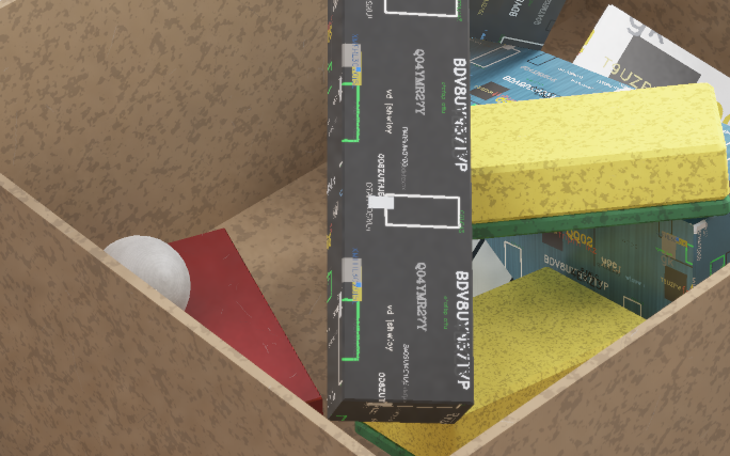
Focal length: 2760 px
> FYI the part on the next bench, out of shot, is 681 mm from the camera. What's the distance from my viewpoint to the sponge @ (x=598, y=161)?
992 mm
